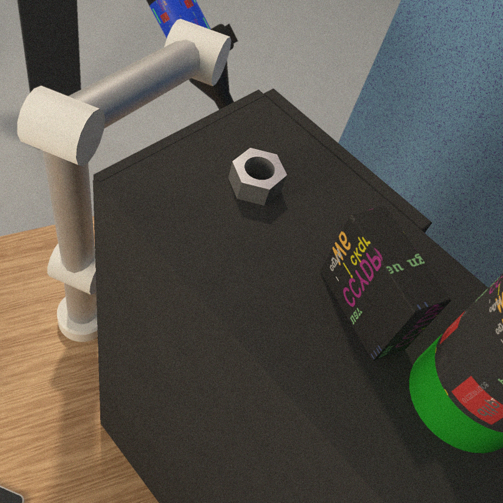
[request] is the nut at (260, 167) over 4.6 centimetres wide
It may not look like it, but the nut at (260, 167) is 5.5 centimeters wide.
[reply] yes
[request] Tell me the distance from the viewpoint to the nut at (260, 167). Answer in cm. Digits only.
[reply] 64.5
